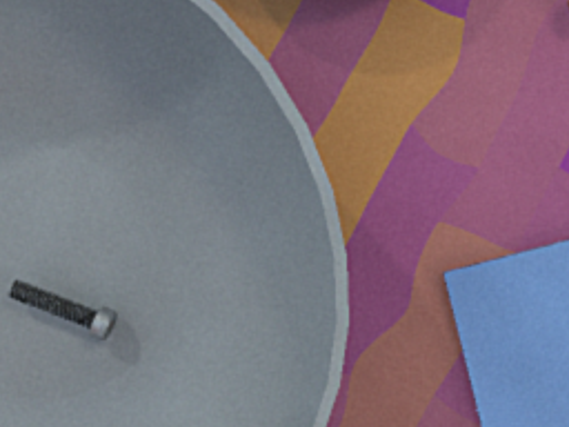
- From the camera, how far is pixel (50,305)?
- 234 mm
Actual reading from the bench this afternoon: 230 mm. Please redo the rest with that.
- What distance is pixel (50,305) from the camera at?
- 230 mm
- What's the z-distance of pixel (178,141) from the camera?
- 225 mm
